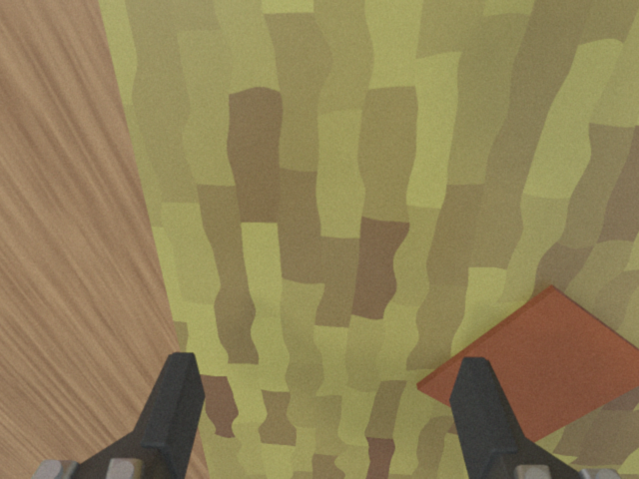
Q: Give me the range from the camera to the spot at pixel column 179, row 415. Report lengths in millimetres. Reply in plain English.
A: The z-distance from the camera to the spot at pixel column 179, row 415 is 104 mm.
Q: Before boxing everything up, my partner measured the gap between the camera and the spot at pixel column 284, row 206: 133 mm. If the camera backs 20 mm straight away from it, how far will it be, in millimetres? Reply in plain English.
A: It works out to 153 mm.
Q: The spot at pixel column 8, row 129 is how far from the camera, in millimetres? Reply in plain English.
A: The range from the camera to the spot at pixel column 8, row 129 is 122 mm.
